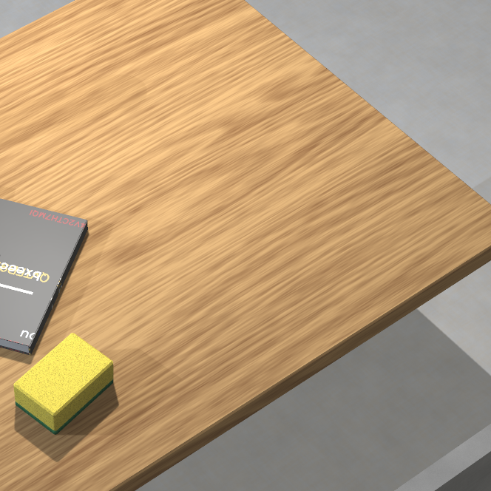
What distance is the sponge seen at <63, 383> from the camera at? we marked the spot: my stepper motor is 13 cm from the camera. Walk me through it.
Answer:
Real size ≈ 9.7 cm
Endpoints: (29, 414), (98, 351)
Apparent size = √((98 - 29)² + (414 - 351)²) = 93 px
Focal length ≈ 1650 px
Depth = focal length × real size / apparent size = 1650 × 9.7 / 93 = 172.1 cm
